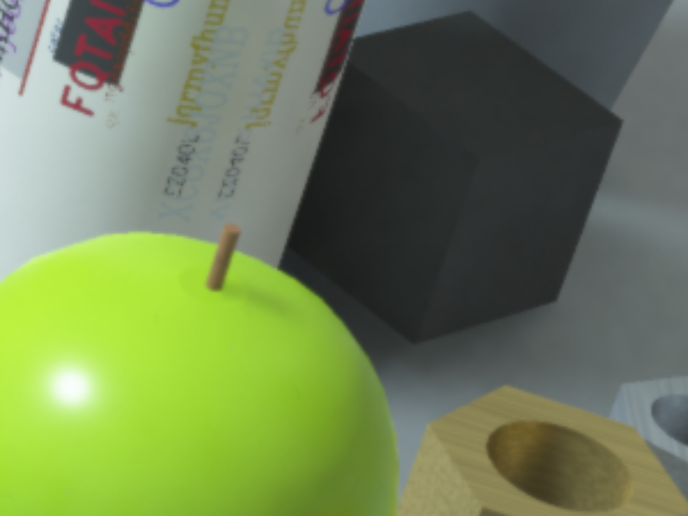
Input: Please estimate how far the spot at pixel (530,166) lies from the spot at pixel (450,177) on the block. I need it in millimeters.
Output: 16 mm
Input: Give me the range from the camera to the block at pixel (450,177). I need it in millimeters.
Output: 810 mm
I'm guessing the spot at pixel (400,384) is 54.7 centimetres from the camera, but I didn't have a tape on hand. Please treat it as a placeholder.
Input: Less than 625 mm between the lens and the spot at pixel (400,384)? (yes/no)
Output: no
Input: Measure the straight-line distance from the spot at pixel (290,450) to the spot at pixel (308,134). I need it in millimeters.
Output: 126 mm
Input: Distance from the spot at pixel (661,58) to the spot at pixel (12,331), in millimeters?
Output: 291 mm
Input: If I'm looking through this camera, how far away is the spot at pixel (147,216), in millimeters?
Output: 779 mm
